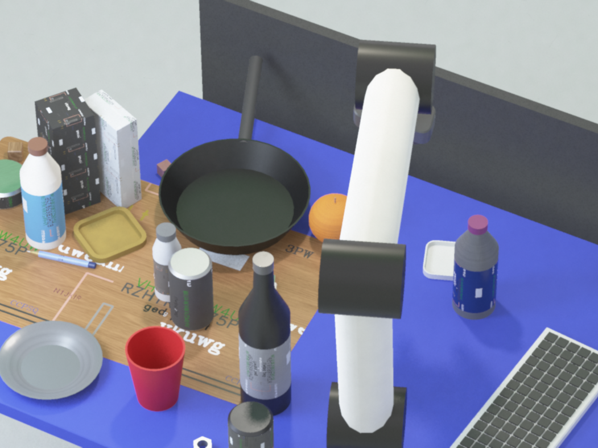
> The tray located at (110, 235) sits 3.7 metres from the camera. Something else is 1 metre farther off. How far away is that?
4.7 metres
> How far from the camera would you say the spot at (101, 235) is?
About 3.7 metres
